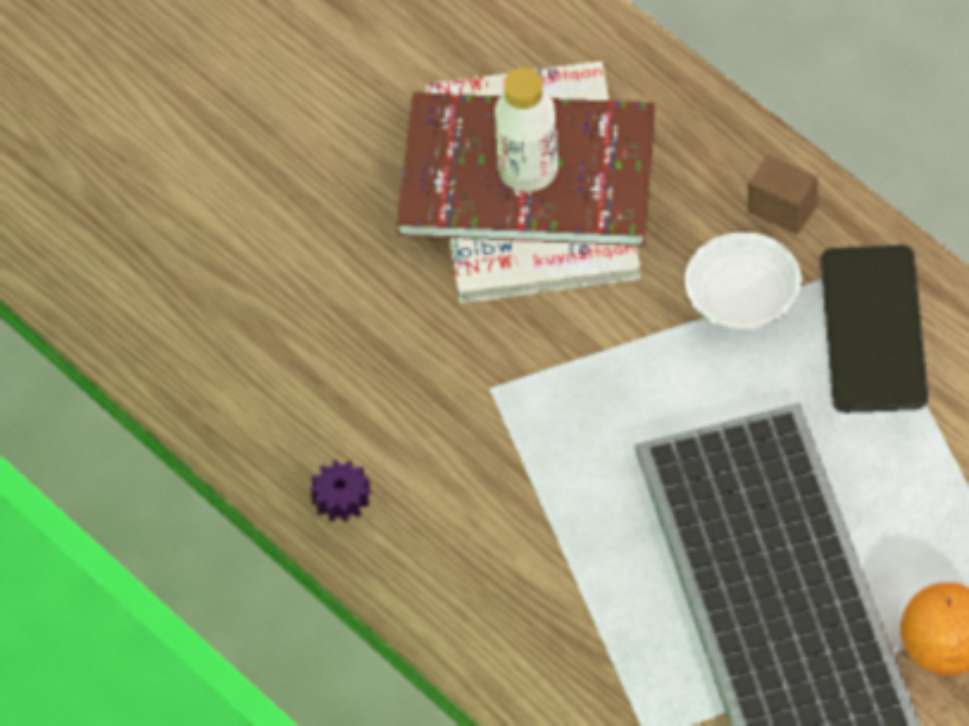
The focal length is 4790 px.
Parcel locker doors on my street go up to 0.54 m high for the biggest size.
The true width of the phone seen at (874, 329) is 0.07 m.
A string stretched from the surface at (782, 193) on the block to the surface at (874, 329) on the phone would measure 0.13 m.
